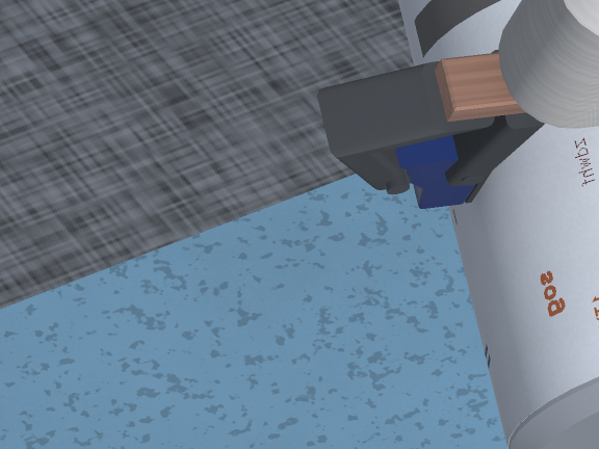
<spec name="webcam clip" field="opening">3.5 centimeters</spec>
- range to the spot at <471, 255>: 102.9 centimeters.
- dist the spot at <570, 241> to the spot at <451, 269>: 21.6 centimeters.
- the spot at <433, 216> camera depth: 123.4 centimeters.
